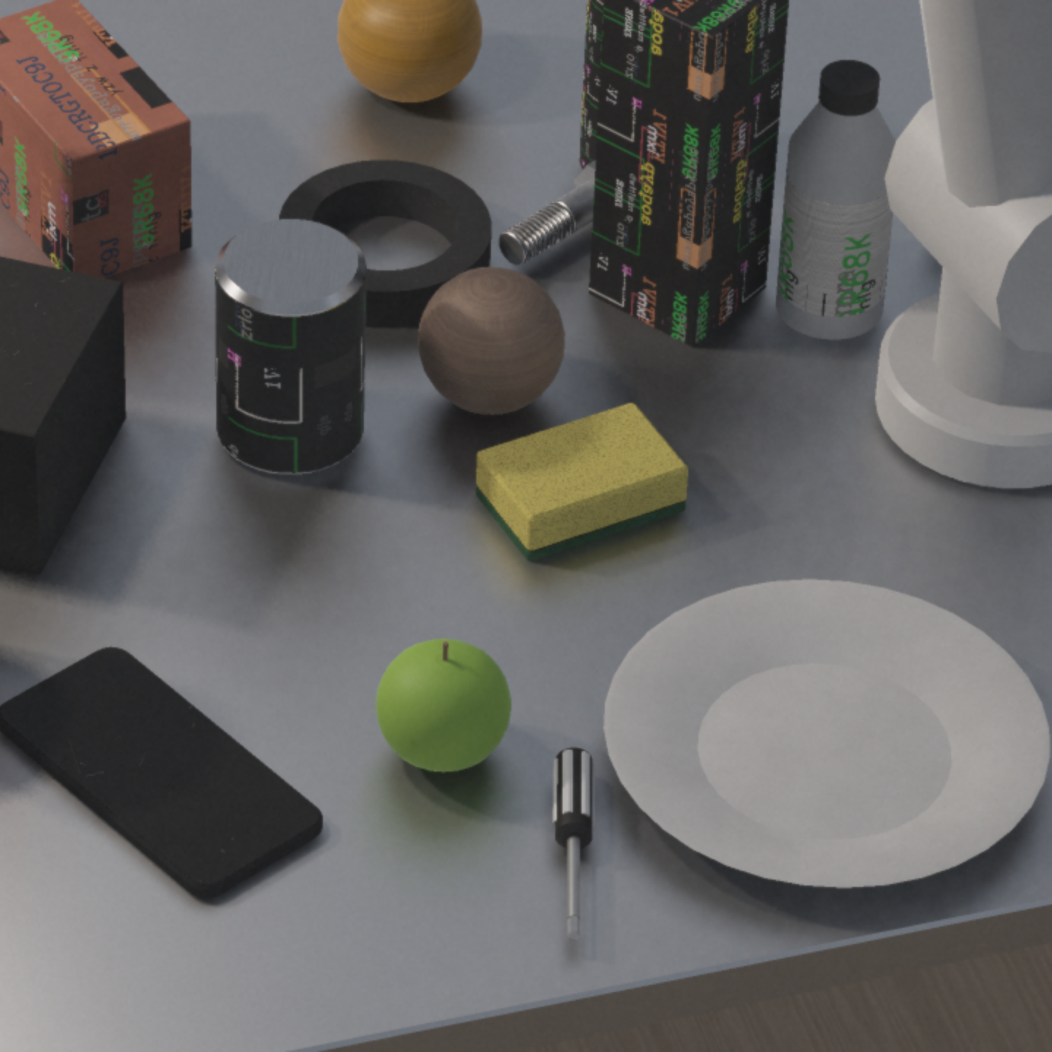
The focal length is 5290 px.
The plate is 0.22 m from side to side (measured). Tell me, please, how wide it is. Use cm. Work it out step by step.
Real span = 22.0 cm (given)
Answer: 22.0 cm
